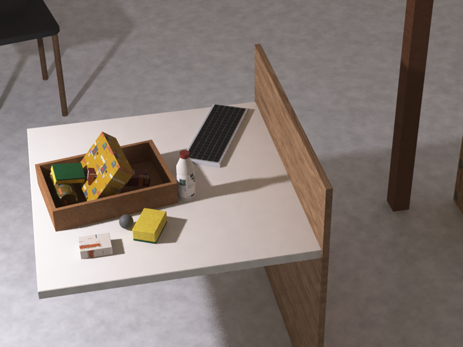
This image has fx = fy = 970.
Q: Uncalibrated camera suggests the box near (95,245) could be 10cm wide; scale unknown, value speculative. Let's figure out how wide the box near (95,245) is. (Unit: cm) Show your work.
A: Depth ~ 275.1 cm
Endpoints: (79, 248), (111, 243)
Apparent size = sqrt((111 - 79)**2 + (248 - 243)**2) = 32 px
Actual size = depth * apparent size / focal length = 275.1 * 32 / 970 = 9.1 cm
